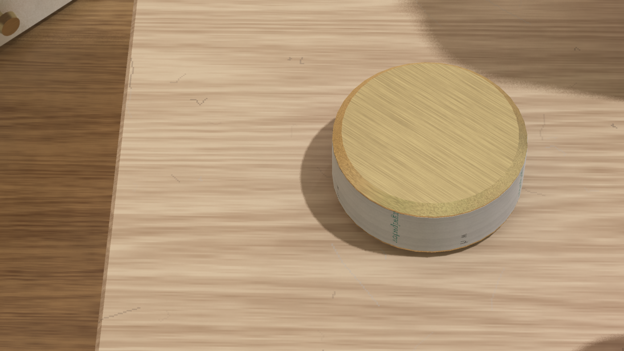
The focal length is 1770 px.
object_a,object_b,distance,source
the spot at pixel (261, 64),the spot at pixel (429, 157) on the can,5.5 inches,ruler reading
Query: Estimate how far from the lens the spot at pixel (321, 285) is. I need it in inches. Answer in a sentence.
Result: Relative to the camera, the spot at pixel (321, 285) sits at a depth of 36.2 inches.
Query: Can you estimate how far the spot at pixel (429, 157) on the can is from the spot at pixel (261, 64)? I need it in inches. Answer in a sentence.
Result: The segment joining the spot at pixel (429, 157) on the can and the spot at pixel (261, 64) has a length of 5.5 inches.
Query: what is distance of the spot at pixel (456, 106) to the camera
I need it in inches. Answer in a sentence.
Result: The scene depth at the spot at pixel (456, 106) is 36.9 inches.
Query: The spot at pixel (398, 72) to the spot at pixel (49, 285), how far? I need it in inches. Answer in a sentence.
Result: The Euclidean distance from the spot at pixel (398, 72) to the spot at pixel (49, 285) measures 50.1 inches.
